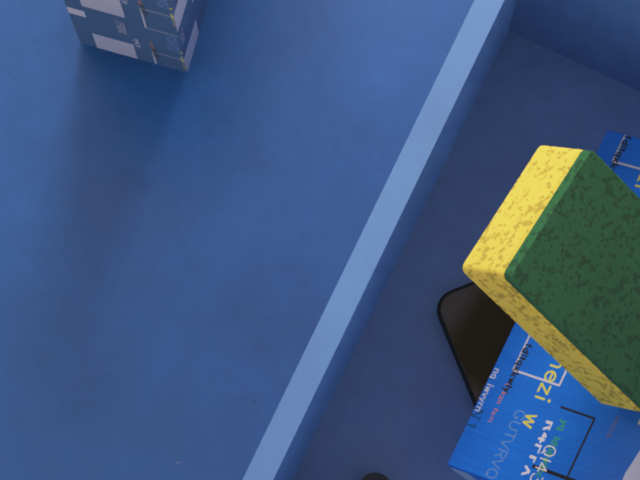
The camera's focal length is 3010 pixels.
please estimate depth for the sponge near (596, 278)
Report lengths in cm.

132

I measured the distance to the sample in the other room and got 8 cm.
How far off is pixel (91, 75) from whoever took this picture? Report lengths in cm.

152

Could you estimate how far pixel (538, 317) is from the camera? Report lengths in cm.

131

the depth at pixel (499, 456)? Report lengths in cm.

140

